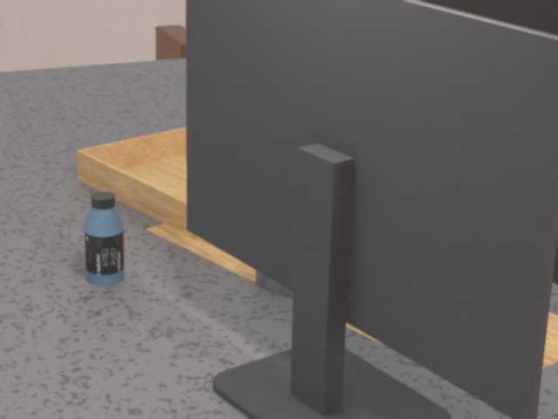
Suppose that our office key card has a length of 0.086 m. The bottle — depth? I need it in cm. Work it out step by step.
Actual span ≈ 11.9 cm
Opposite edges: (102, 191), (105, 285)
Apparent span = sqrt((105 - 102)^2 + (285 - 191)^2) = 94 px
Focal length ≈ 1210 px
Distance from the camera = focal length * actual span / apparent span = 1210 * 11.9 / 94 = 153.2 cm
